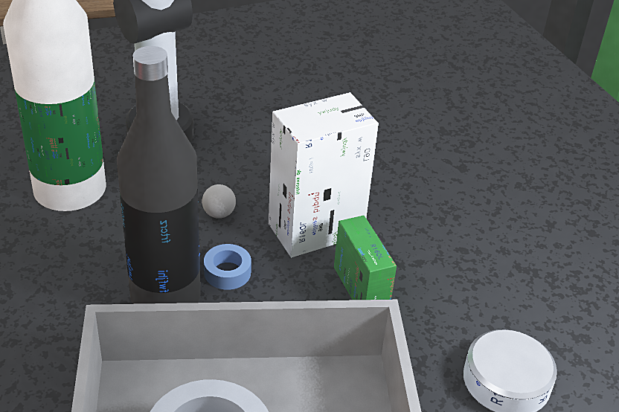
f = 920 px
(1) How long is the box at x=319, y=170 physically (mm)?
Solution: Estimated 176 mm.
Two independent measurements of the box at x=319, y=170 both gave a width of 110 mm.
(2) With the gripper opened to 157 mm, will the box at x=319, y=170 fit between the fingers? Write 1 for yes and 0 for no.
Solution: 1
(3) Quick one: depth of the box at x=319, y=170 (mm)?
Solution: The depth is 966 mm.
